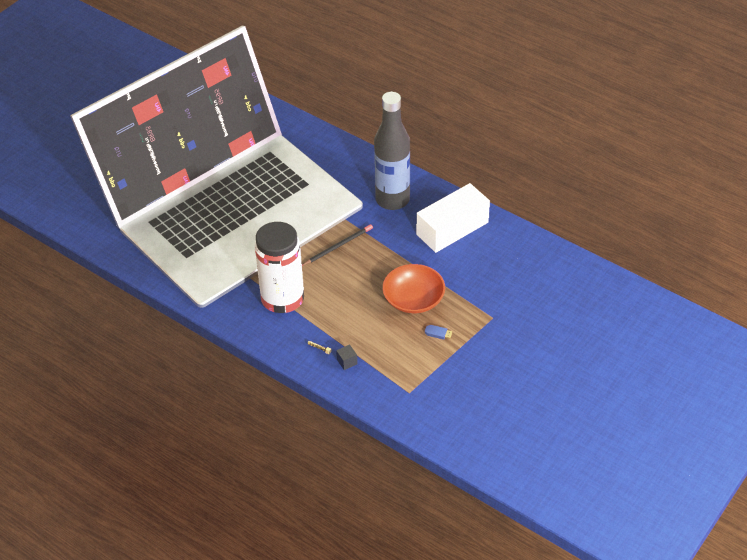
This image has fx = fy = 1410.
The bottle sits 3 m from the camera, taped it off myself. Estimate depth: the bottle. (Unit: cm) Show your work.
Depth ≈ 300.0 cm (your figure)
So the depth is 300.0 cm.
